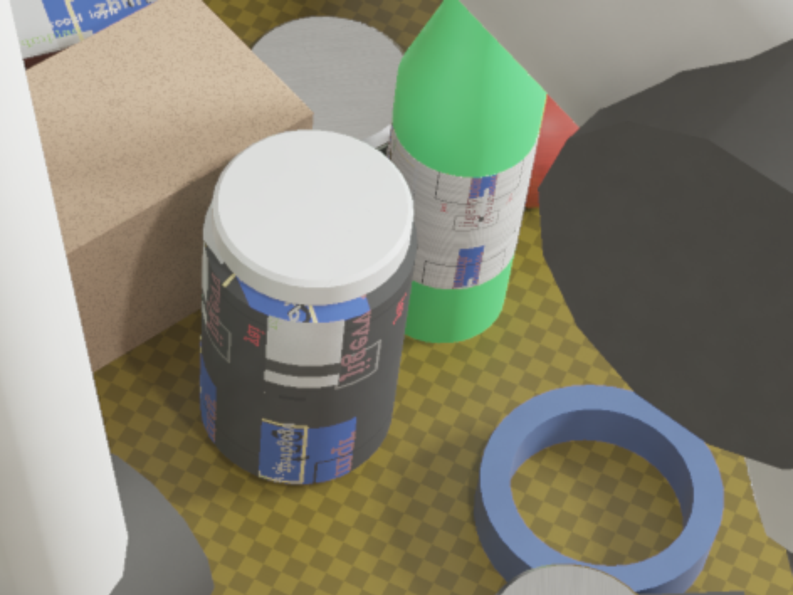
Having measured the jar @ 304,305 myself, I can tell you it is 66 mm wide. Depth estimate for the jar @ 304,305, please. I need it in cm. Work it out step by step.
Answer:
True size = 6.6 cm (given)
Edge pixels: (203, 303), (408, 310)
Apparent size = sqrt((408 - 203)^2 + (310 - 303)^2) = 205 px
Focal length ≈ 2300 px
Depth = focal length * true size / apparent size = 2300 * 6.6 / 205 = 74.0 cm
